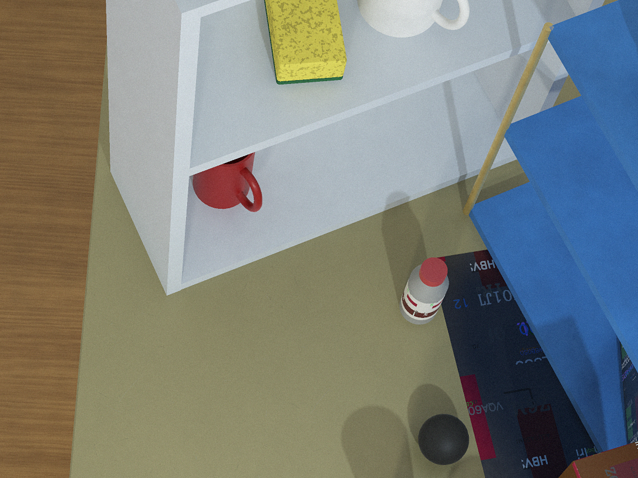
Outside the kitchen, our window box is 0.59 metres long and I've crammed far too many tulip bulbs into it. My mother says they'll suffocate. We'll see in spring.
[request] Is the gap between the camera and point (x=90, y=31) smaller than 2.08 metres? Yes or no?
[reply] no
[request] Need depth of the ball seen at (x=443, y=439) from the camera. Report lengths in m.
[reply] Depth: 1.86 metres.
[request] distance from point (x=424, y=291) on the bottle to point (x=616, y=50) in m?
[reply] Roughly 0.39 metres.
